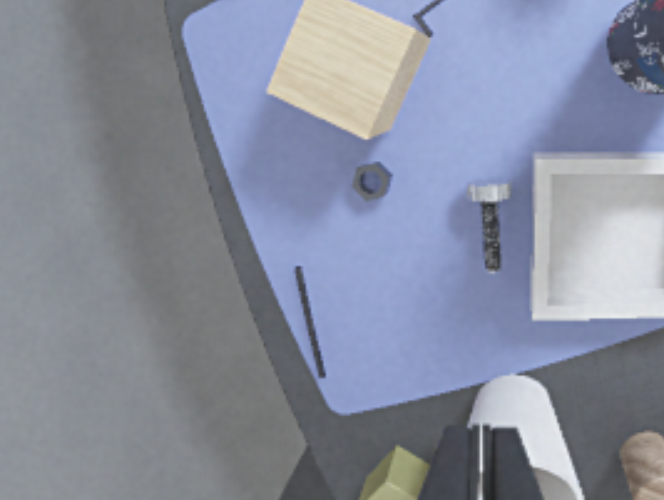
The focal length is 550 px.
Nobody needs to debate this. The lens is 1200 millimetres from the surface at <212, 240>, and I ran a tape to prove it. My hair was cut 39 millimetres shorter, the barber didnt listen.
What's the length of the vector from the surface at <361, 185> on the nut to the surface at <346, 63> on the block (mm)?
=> 104 millimetres.
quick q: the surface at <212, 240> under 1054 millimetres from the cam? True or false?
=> False.
